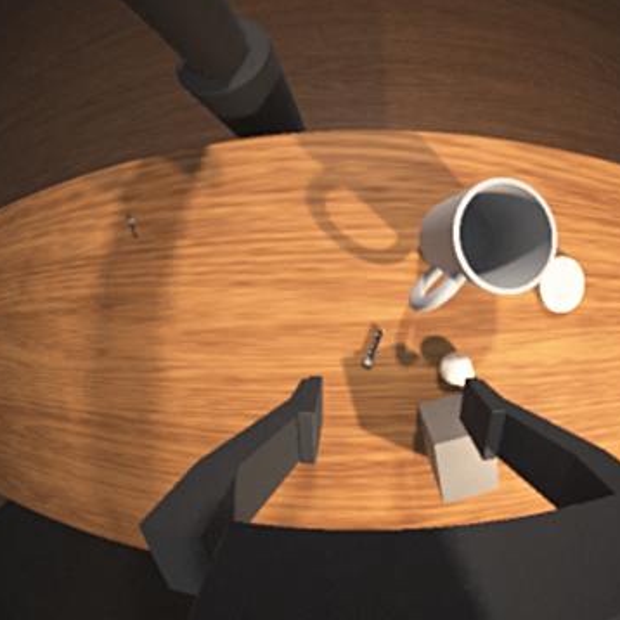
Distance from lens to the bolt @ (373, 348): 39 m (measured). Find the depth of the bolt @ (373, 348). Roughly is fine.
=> 39 m can't be right. It looks like about 0.29 m.
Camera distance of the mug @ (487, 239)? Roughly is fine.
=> about 0.26 m
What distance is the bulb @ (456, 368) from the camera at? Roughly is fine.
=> about 0.26 m
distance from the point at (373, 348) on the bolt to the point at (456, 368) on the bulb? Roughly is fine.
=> about 0.07 m
